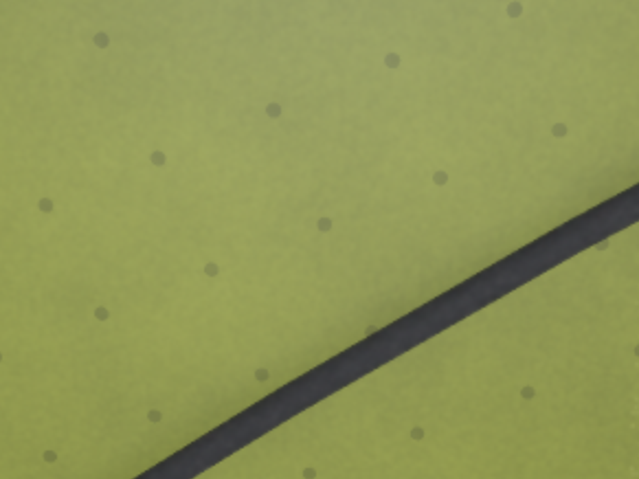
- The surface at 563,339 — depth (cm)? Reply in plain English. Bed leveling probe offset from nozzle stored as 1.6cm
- The z-distance from the camera to the surface at 563,339 is 11.1cm.
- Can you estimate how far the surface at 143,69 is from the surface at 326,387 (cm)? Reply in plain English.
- Between the surface at 326,387 and the surface at 143,69, the distance is 3.2cm.
